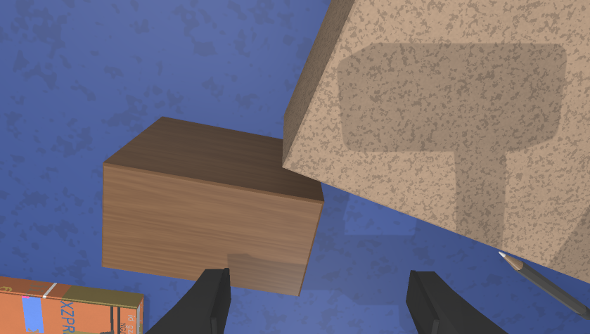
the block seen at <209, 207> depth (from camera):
0.13 m
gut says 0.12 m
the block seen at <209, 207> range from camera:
0.13 m
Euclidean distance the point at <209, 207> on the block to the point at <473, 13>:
0.11 m
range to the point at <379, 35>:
0.11 m
